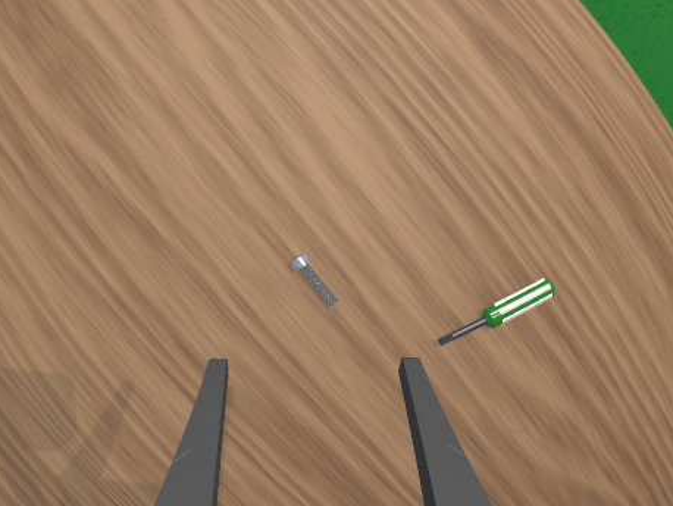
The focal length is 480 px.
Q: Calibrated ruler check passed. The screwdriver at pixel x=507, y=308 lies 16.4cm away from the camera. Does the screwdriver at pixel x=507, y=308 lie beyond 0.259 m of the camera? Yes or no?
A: No
